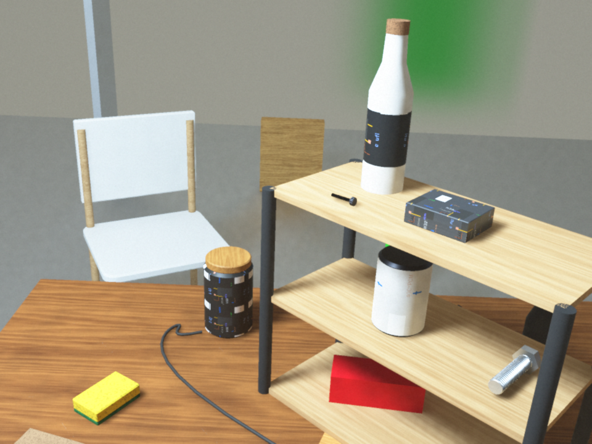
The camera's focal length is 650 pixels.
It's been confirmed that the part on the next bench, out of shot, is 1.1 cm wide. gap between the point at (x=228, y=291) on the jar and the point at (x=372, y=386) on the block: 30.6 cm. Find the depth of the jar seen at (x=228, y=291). 114.1 cm
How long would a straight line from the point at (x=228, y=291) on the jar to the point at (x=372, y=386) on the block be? 30.6 cm
